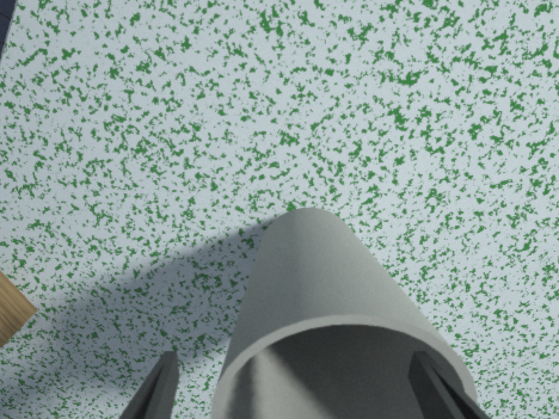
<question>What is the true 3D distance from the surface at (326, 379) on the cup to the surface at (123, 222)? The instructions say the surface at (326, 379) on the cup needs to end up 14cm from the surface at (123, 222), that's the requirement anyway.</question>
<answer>13.7cm</answer>
